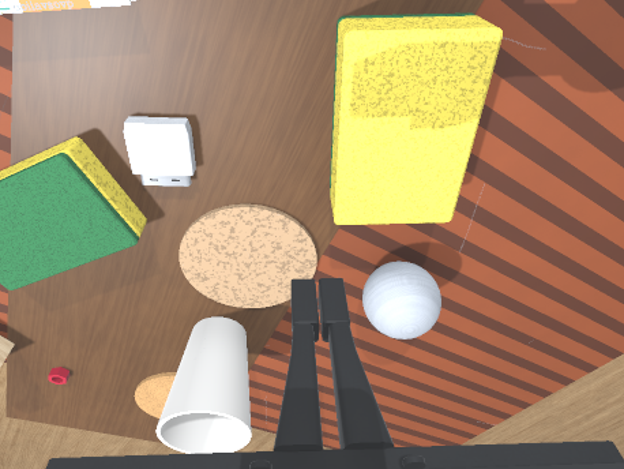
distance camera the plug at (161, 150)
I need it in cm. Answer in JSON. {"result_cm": 23.9}
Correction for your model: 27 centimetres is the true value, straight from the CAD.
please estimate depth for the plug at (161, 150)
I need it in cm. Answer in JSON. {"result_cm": 27}
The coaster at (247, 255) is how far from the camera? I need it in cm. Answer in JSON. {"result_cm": 34.5}
